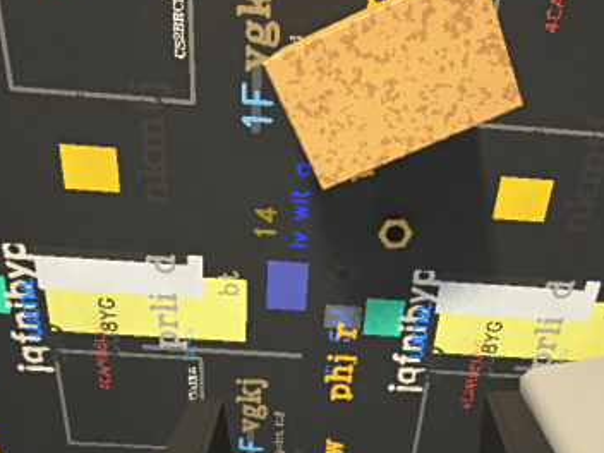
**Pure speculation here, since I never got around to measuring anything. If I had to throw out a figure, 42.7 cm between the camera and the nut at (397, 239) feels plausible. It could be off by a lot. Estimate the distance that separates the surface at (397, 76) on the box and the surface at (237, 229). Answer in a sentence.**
The straight-line distance between the surface at (397, 76) on the box and the surface at (237, 229) is 13.9 cm.

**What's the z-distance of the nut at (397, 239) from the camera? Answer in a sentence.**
The distance from the camera to the nut at (397, 239) is 27.6 cm.

